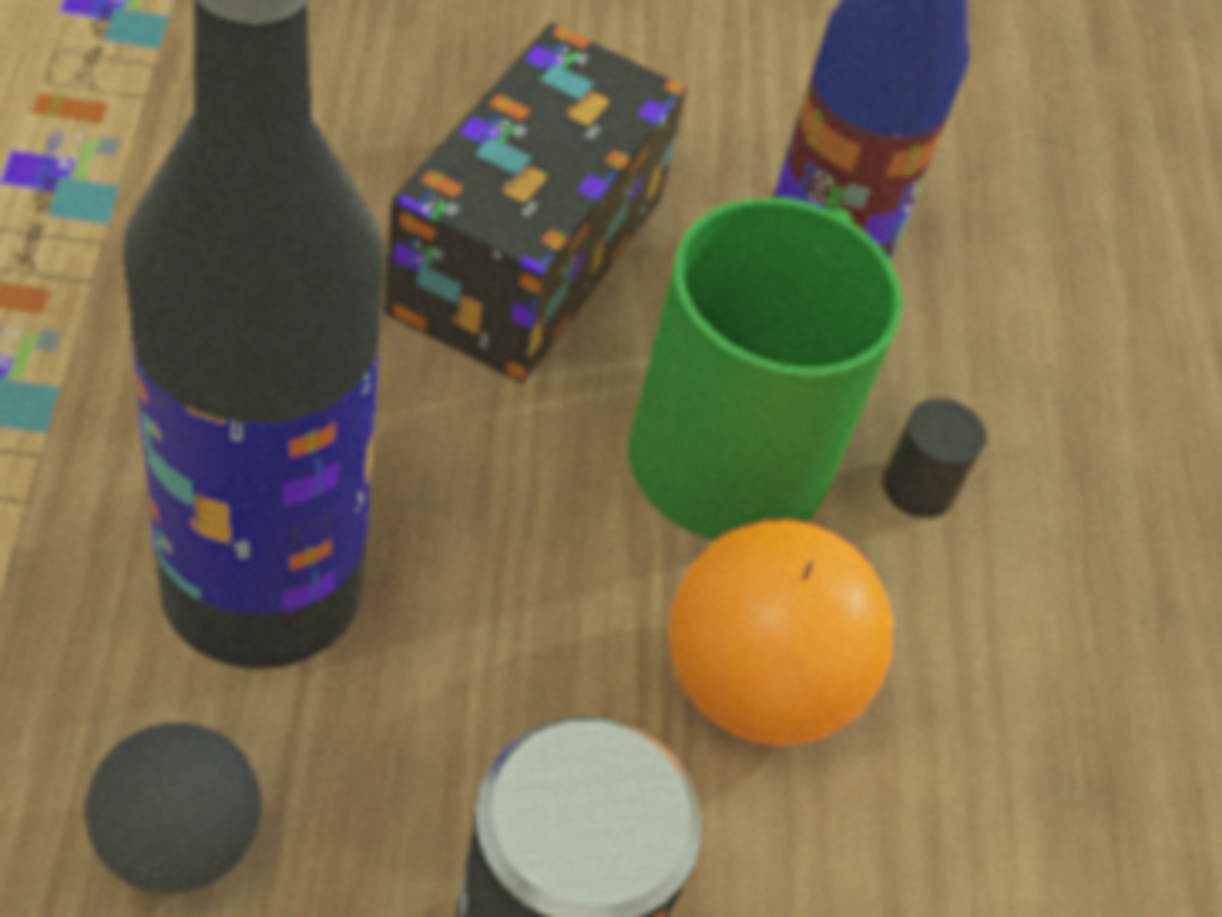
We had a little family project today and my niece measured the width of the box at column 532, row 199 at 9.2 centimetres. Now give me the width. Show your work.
Actual span: about 9.2 cm (your figure)
There's nothing to calculate: the width is 9.2 cm.
